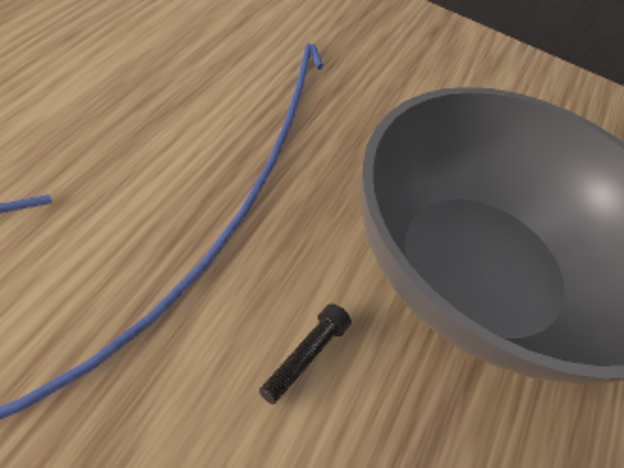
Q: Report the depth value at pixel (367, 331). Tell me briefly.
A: The depth is 17 centimeters.
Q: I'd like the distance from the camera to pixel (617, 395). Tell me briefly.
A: Looks like 17.8 centimeters.
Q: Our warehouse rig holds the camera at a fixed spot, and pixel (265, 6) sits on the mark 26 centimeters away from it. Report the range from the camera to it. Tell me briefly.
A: The answer is 26 centimeters.
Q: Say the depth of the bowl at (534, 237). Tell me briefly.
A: The camera is 20.3 centimeters from the bowl at (534, 237).
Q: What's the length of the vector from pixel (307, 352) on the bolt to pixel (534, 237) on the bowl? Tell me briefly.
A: 10 centimeters
